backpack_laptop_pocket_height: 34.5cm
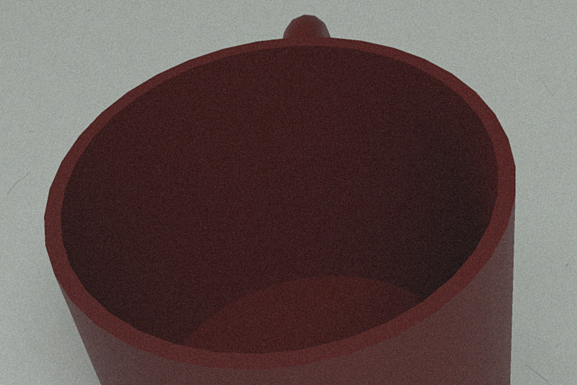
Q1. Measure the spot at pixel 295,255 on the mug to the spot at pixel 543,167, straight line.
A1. 7.8cm.

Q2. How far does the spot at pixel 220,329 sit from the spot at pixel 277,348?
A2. 1.6cm.

